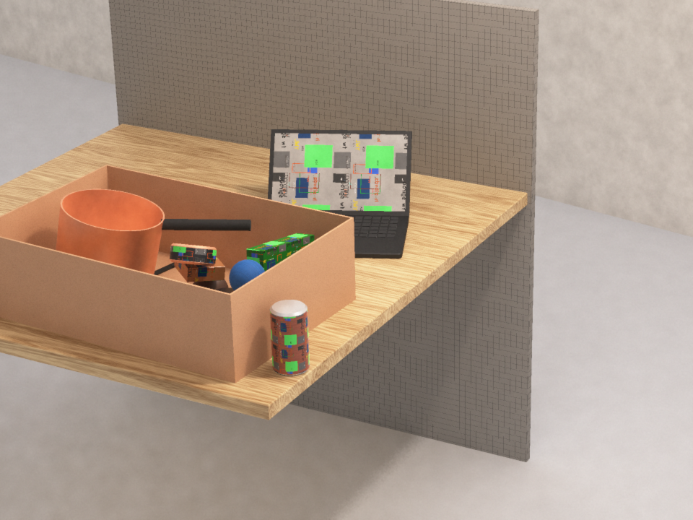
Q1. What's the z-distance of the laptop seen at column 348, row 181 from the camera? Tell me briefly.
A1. I'd estimate 375 centimetres.

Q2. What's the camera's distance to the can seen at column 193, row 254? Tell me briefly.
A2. Looks like 319 centimetres.

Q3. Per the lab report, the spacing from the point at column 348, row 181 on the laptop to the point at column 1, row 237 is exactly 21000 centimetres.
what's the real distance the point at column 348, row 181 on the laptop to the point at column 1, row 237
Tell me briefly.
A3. That 21000 centimetres doesn't fit this picture. I'd estimate 82 centimetres.

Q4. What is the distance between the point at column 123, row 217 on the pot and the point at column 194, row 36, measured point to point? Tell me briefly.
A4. roughly 83 centimetres

